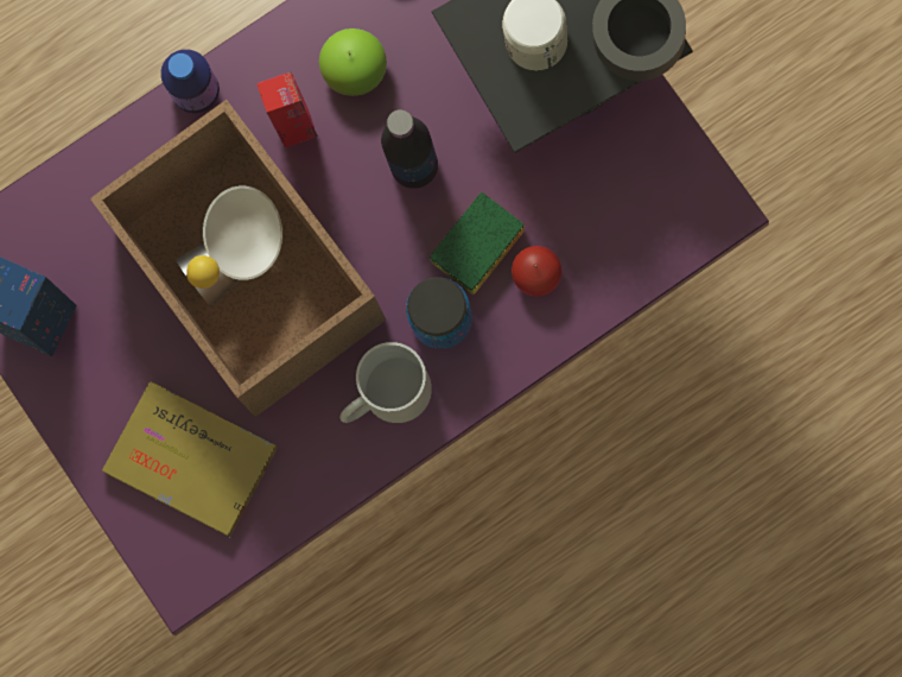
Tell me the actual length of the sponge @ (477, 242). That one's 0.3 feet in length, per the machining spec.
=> 0.3 feet
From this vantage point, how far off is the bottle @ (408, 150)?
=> about 9.9 feet
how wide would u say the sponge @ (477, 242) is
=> about 0.2 feet
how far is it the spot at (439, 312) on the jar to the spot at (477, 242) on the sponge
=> about 0.3 feet
